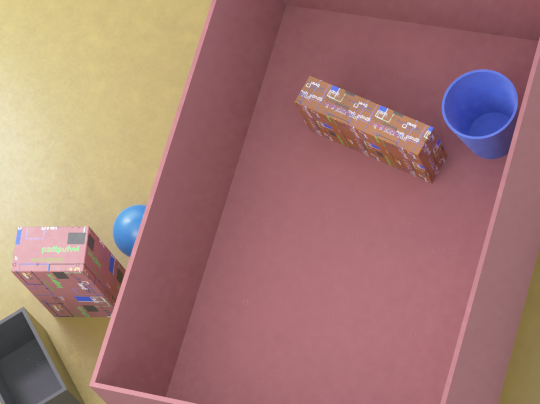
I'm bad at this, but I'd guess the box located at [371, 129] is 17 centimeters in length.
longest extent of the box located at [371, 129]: 19 centimeters
